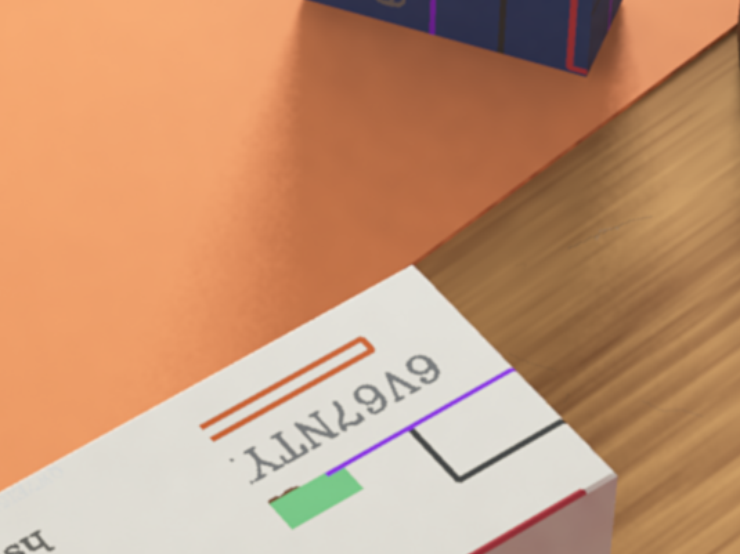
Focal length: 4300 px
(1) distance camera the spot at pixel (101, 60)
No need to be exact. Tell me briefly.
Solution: Depth: 98 centimeters.
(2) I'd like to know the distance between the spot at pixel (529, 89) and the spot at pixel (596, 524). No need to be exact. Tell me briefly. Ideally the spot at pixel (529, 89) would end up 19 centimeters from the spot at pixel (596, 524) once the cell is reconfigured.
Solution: 18 centimeters
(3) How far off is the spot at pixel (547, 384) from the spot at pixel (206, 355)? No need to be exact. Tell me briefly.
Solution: Somewhere around 7 centimeters.
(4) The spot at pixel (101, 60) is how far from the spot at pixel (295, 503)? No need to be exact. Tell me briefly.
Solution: Roughly 21 centimeters in a straight line.
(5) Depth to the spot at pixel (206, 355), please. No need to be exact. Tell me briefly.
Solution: Around 93 centimeters.
